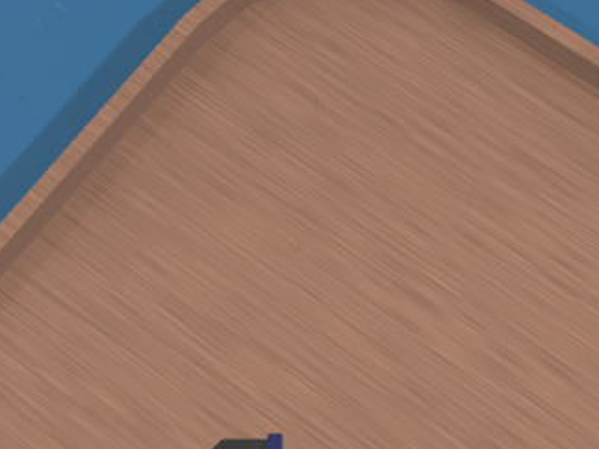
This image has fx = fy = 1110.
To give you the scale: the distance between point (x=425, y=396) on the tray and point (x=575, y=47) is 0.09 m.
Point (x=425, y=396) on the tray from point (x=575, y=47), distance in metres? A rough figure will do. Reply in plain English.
From point (x=425, y=396) on the tray to point (x=575, y=47) it is 0.09 m.

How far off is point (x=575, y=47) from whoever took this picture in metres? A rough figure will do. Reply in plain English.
Relative to the camera, point (x=575, y=47) sits at a depth of 0.26 m.

